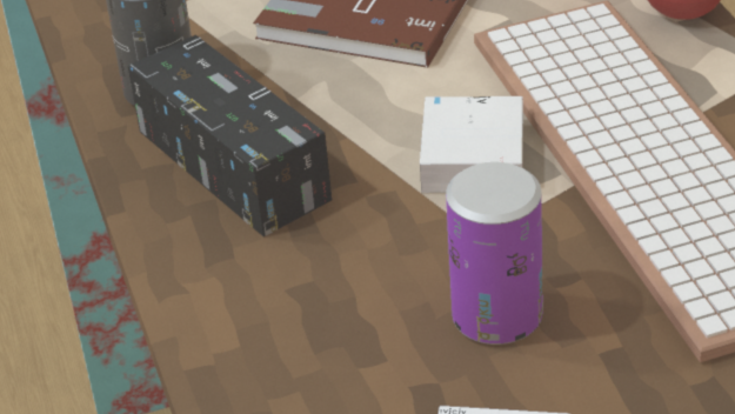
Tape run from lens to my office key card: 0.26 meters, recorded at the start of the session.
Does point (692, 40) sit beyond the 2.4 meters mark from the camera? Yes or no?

No

